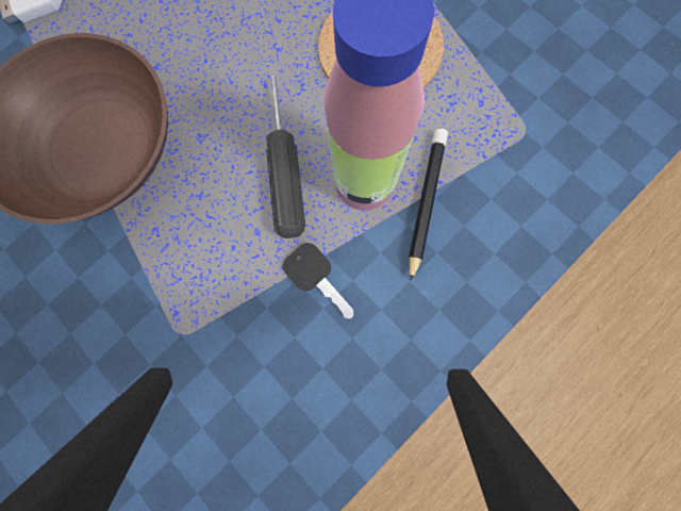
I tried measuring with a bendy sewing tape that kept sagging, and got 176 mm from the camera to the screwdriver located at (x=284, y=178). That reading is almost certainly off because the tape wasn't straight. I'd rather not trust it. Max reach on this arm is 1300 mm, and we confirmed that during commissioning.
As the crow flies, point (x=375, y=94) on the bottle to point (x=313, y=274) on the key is 126 mm.
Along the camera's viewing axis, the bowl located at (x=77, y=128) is 234 mm out.
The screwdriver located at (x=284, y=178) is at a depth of 206 mm.
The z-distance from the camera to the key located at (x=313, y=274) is 213 mm.
